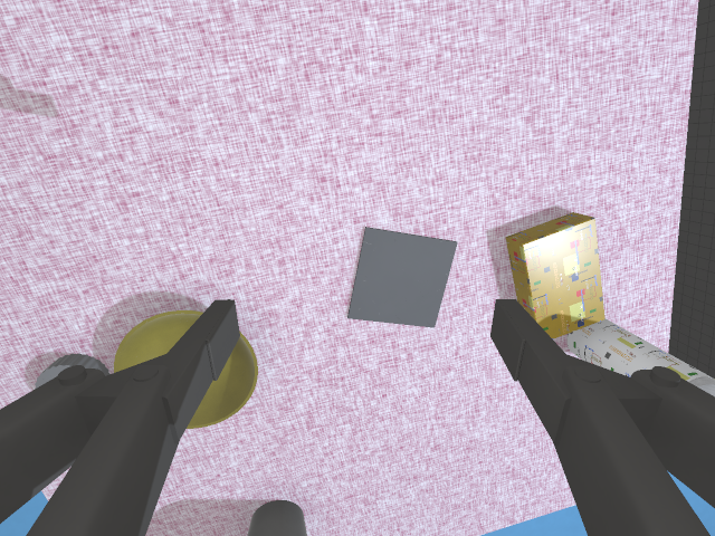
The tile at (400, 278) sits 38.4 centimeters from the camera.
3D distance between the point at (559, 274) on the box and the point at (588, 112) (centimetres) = 15.8
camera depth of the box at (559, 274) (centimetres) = 37.9
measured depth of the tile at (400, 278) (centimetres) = 38.4
